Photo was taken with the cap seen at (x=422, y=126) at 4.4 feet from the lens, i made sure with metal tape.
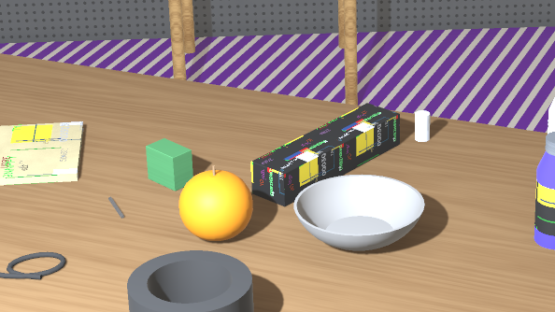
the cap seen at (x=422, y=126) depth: 4.4 feet
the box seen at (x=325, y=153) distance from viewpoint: 4.2 feet
